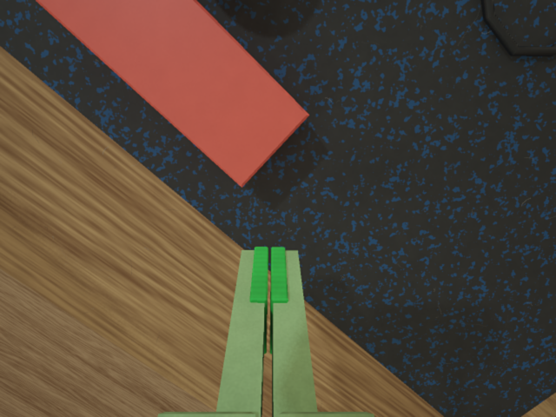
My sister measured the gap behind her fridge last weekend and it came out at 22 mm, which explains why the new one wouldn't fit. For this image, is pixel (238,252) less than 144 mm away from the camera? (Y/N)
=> N
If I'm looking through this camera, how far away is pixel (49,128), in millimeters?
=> about 163 mm
